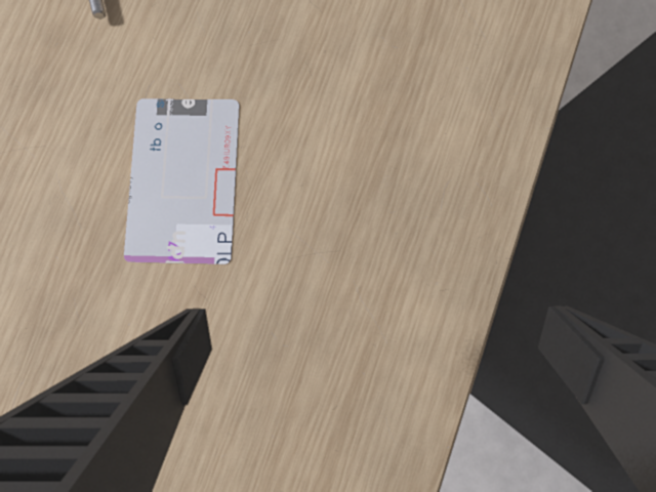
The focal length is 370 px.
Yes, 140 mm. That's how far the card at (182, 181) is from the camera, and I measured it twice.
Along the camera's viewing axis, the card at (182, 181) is 140 mm out.
